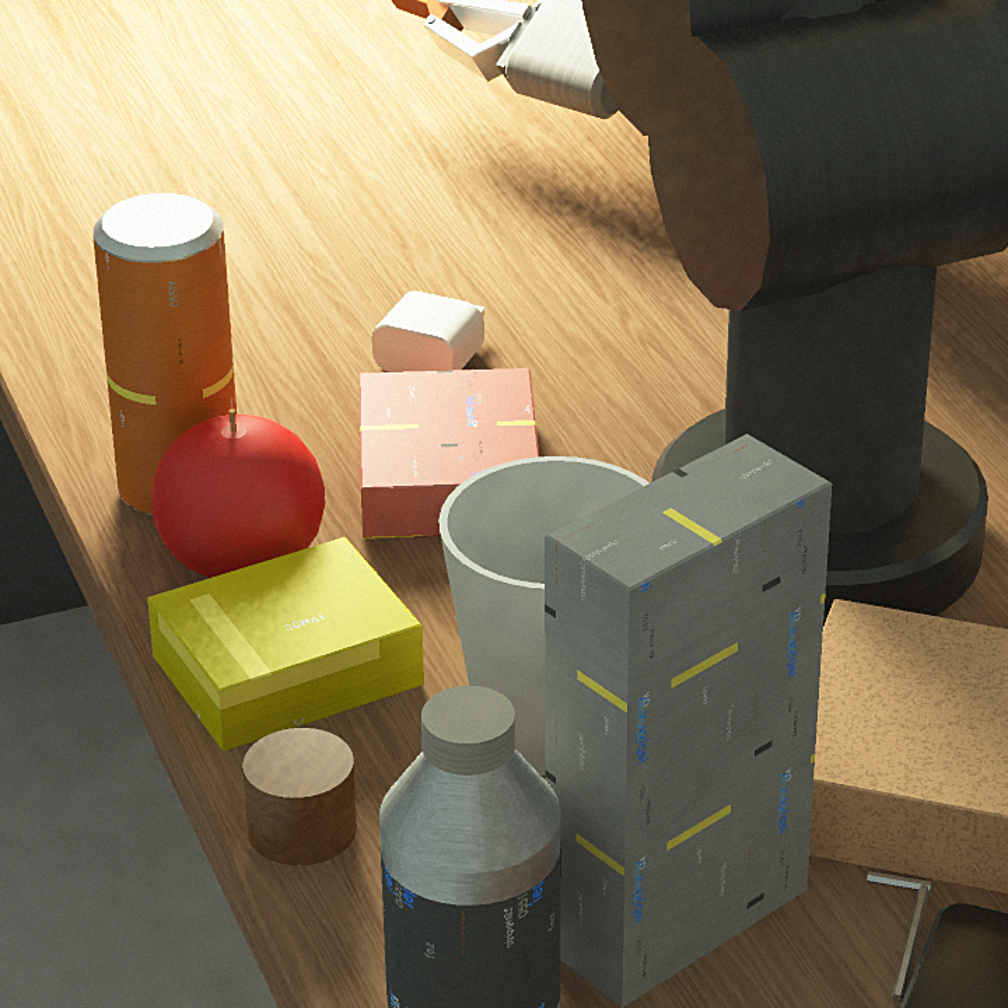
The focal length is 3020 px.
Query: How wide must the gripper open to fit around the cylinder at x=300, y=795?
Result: ~0.04 m.
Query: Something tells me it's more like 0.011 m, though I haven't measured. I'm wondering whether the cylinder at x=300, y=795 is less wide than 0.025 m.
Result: No.
